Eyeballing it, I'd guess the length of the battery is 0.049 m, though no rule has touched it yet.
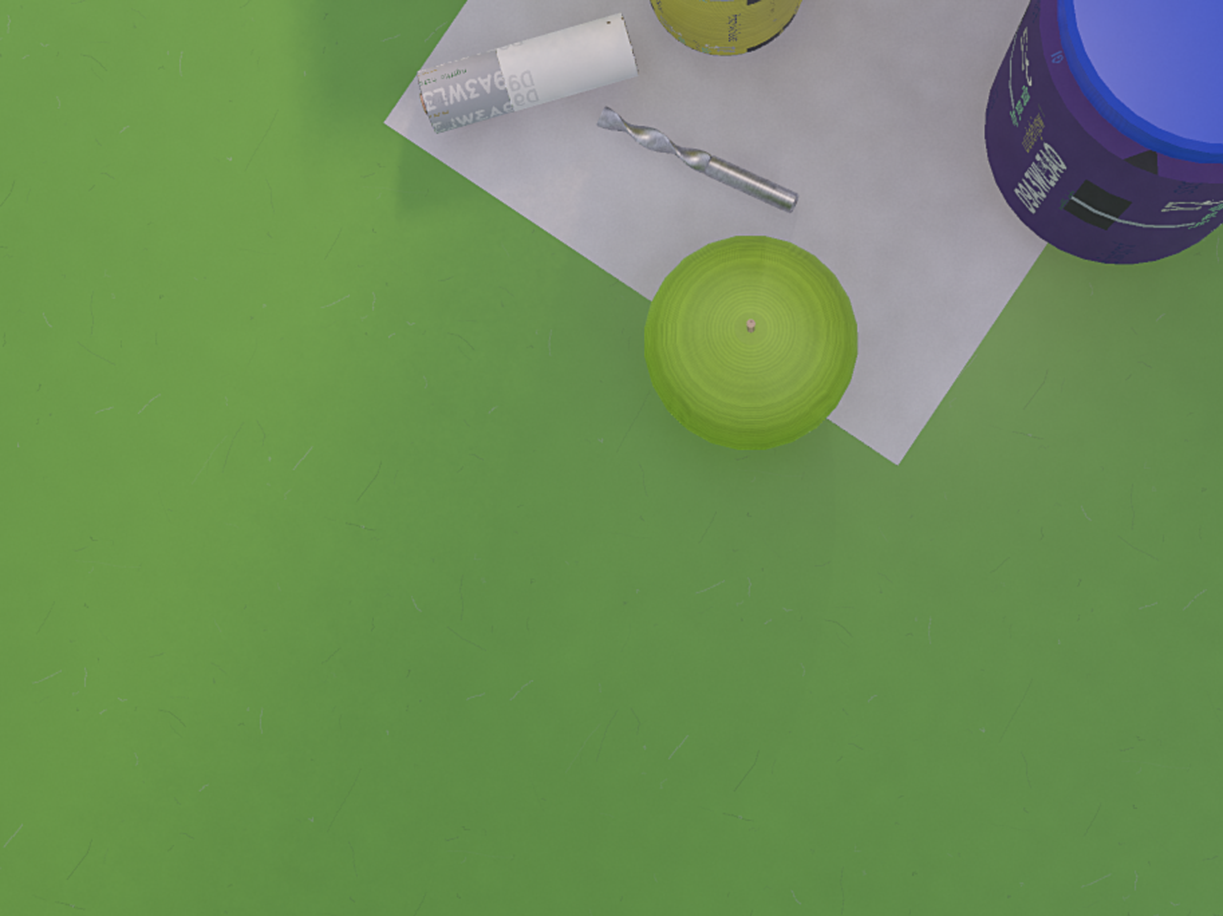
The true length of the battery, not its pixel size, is 0.07 m.
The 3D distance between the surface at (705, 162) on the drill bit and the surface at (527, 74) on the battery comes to 0.065 m.
